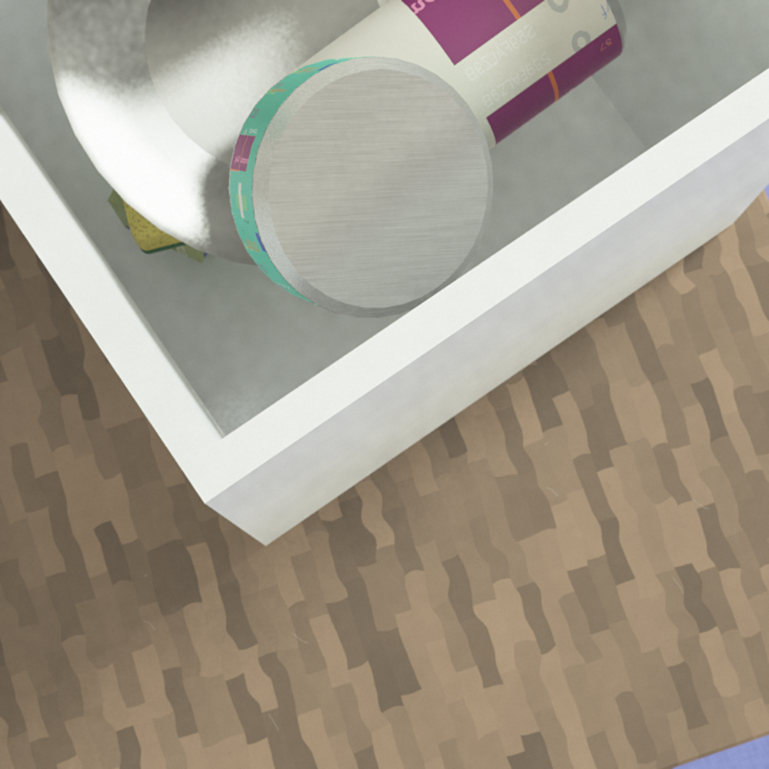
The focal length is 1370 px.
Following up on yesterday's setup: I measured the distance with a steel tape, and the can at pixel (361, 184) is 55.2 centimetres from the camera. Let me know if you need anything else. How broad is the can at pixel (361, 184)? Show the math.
Distance from the camera = 55.2 cm (given)
Edges: (229, 186), (492, 186)
Apparent size = 492 - 229 = 263 px
Real size = distance from the camera · apparent size / focal length = 55.2 · 263 / 1370 = 10.6 cm
